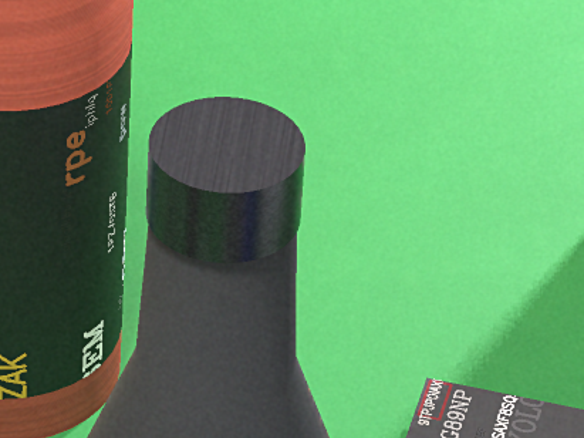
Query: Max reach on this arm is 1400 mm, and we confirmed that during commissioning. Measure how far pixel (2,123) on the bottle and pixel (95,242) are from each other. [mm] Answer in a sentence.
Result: Between pixel (2,123) on the bottle and pixel (95,242), the distance is 52 mm.
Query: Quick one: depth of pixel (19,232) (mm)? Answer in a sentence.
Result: The distance between the lens and pixel (19,232) is 1062 mm.
